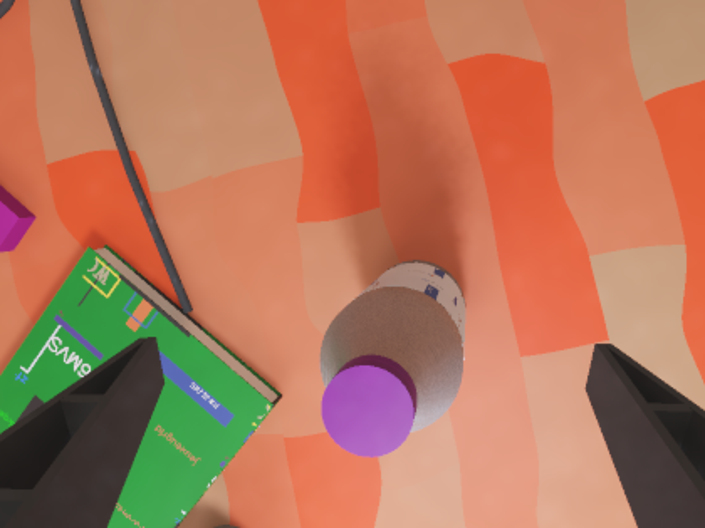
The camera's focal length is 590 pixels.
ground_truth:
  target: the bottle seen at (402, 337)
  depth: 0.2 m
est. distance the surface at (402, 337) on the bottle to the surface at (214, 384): 0.18 m
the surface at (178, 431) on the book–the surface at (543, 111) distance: 0.27 m
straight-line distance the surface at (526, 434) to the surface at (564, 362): 0.05 m
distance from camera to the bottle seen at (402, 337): 0.2 m
